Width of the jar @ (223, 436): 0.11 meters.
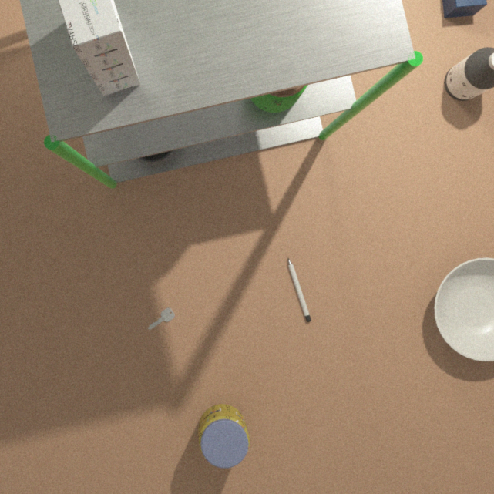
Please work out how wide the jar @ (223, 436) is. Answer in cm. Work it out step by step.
Real size = 11.0 cm (given)
Answer: 11.0 cm
